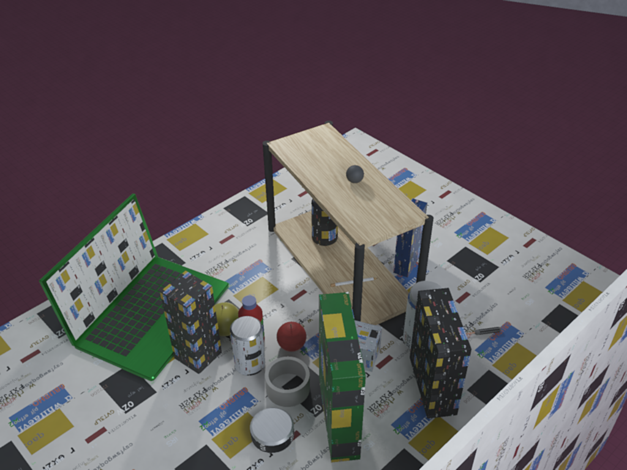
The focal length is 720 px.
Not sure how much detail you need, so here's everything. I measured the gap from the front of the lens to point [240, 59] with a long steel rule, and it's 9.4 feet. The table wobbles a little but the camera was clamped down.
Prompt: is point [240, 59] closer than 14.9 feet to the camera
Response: yes

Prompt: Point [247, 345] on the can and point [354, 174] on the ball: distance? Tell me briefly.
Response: It comes to 1 foot.

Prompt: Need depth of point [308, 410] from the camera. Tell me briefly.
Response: Depth: 3.6 feet.

